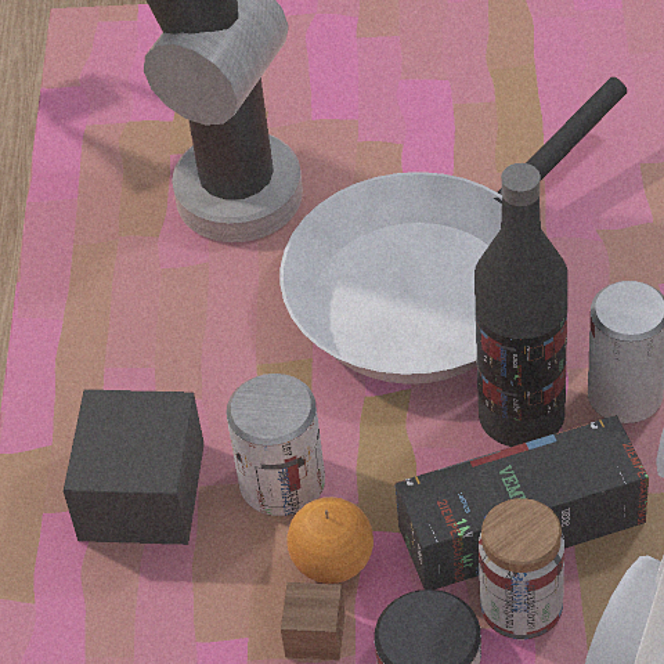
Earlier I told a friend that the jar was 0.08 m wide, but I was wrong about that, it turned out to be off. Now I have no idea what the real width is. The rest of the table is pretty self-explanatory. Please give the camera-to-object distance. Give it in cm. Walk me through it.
True size: about 6.6 cm
Opposite edges: (479, 568), (563, 568)
Size in the image = 563 - 479 = 84 px
Focal length: about 2130 px
Depth = focal length * true size / size in the image = 2130 * 6.6 / 84 = 167.4 cm
